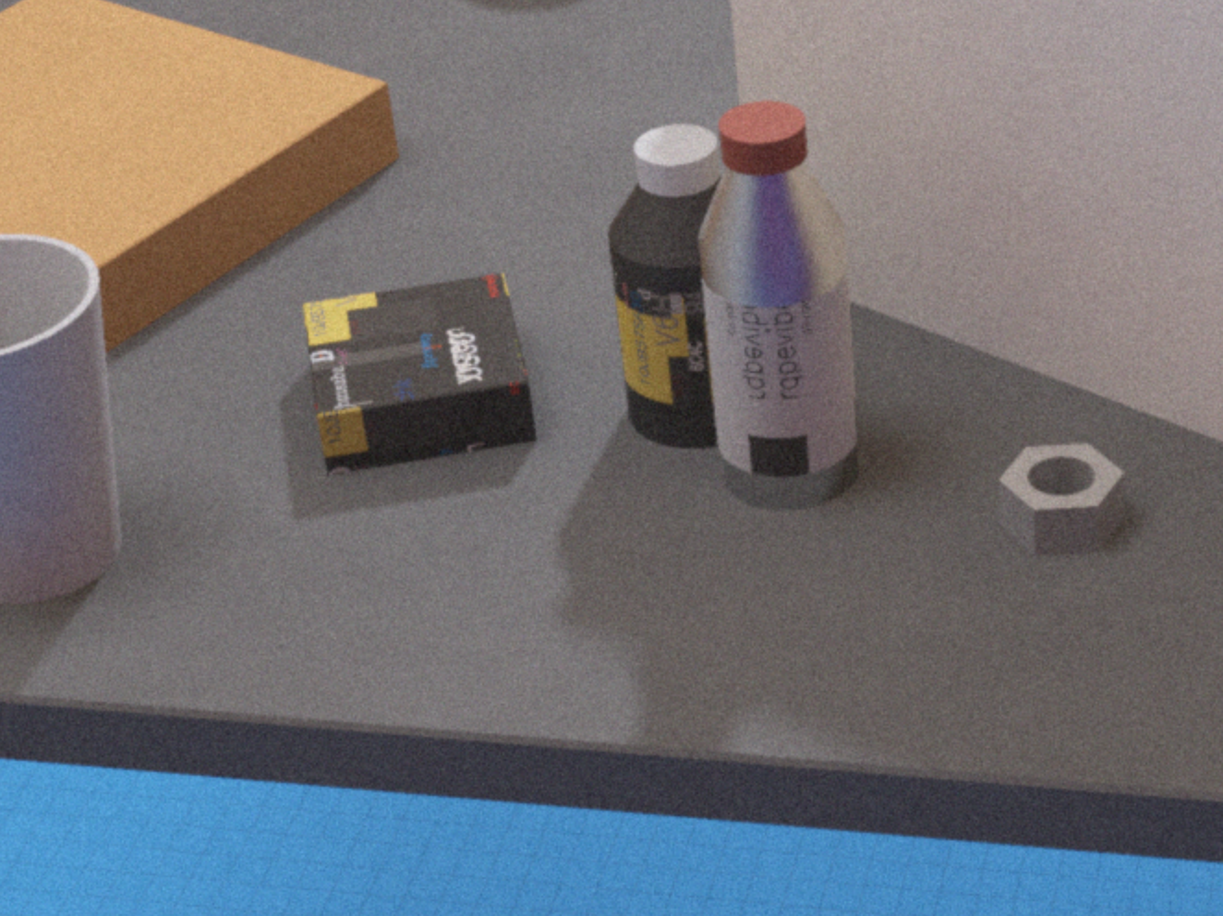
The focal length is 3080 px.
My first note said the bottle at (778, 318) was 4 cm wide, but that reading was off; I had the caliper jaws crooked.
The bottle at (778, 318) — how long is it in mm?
152

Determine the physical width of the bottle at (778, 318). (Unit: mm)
50

